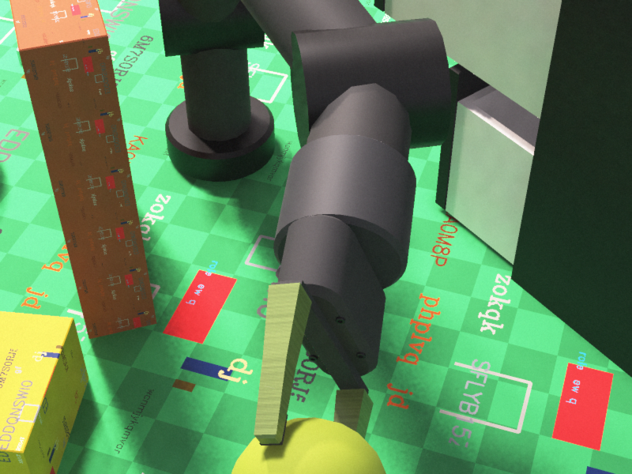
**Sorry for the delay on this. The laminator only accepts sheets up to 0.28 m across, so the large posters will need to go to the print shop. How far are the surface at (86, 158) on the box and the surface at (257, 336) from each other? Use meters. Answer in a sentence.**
The straight-line distance between the surface at (86, 158) on the box and the surface at (257, 336) is 0.22 m.

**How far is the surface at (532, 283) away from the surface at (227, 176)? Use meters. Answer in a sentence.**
Measured in 3D, the distance from the surface at (532, 283) to the surface at (227, 176) is 0.3 m.

